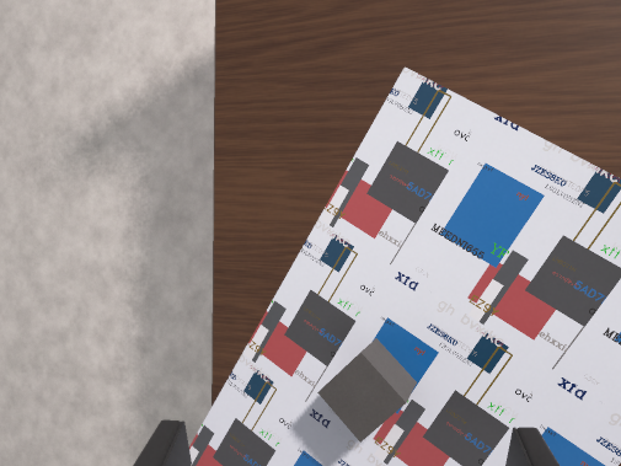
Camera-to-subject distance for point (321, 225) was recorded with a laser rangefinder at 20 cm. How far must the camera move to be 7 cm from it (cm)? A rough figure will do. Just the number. 13
